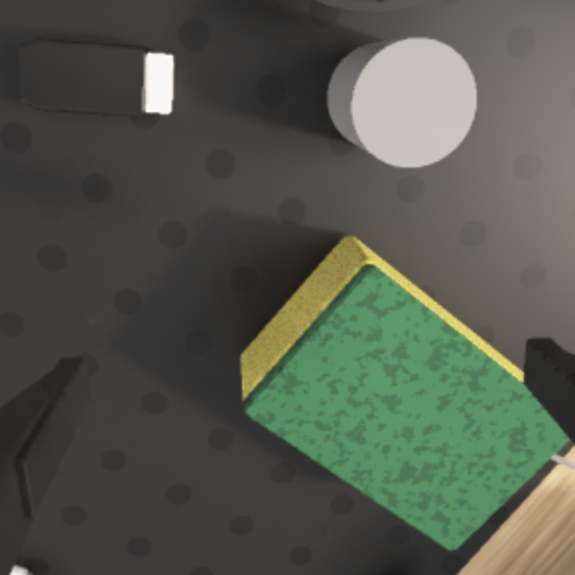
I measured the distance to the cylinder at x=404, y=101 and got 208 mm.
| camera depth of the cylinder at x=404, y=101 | 208 mm |
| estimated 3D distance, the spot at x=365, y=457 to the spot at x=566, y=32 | 213 mm |
